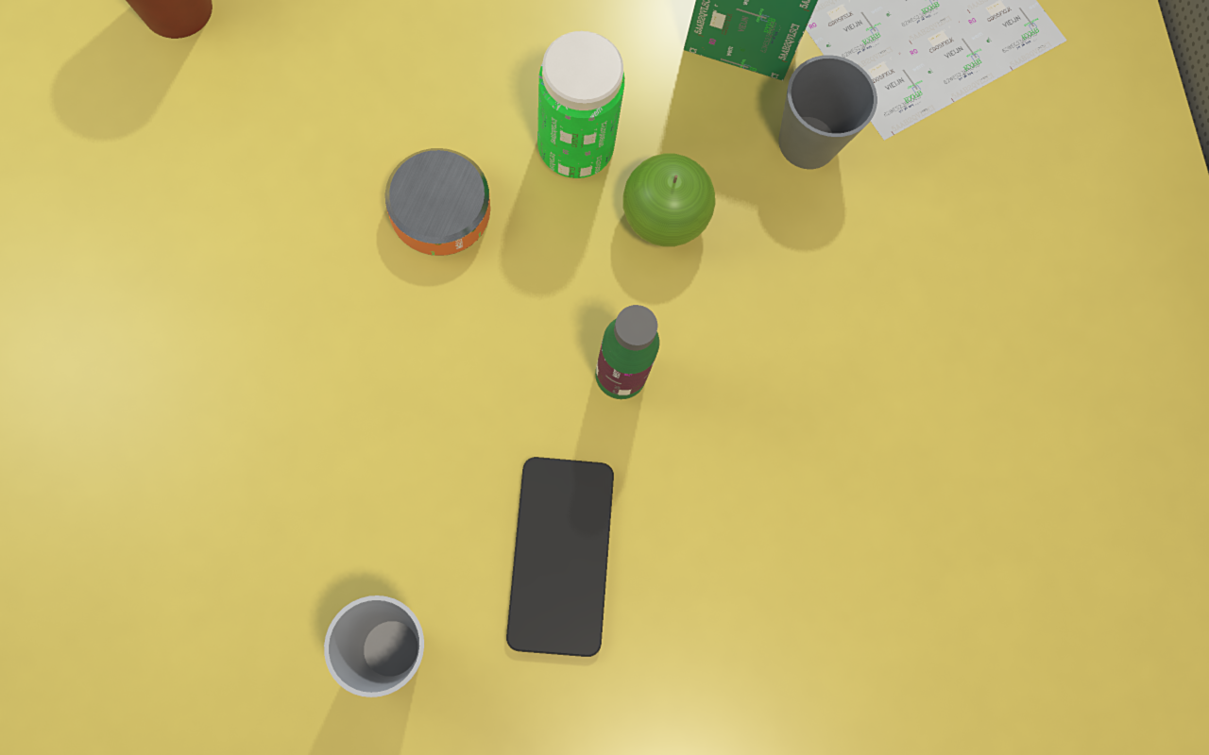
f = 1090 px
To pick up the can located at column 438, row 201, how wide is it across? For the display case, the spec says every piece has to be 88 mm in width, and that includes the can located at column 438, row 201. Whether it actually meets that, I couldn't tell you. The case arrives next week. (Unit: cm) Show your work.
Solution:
Distance from the camera: about 88.7 cm
Edge pixels: (385, 201), (489, 201)
Apparent size = 489 - 385 = 104 px
Physical size = distance from the camera * apparent size / focal length = 88.7 * 104 / 1090 = 8.5 cm
